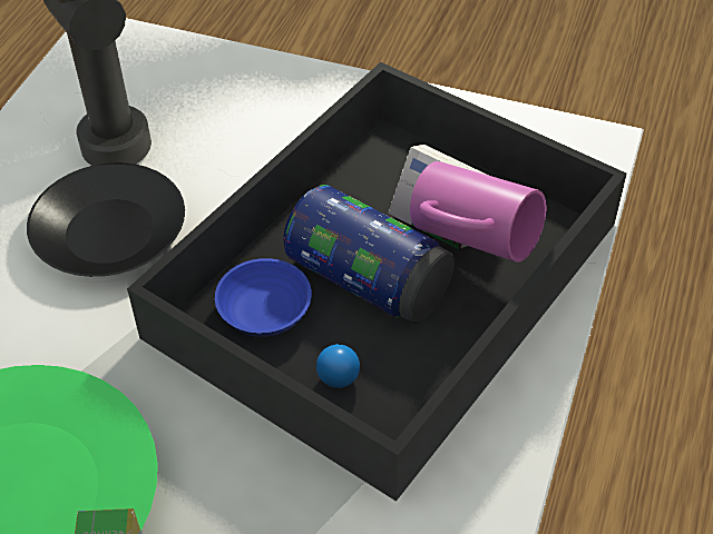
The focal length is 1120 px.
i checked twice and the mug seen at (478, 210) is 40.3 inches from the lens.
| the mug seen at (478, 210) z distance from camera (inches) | 40.3 |
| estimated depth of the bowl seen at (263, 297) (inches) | 43.3 |
